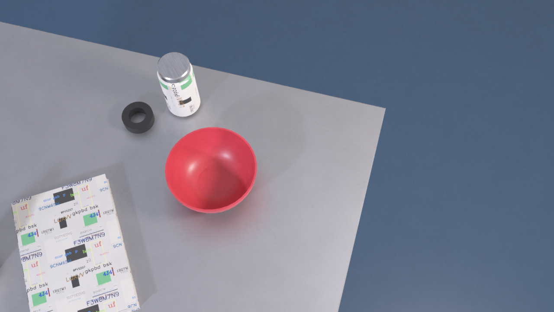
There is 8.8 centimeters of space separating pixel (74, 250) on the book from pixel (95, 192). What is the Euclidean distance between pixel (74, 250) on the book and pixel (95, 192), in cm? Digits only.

8.8

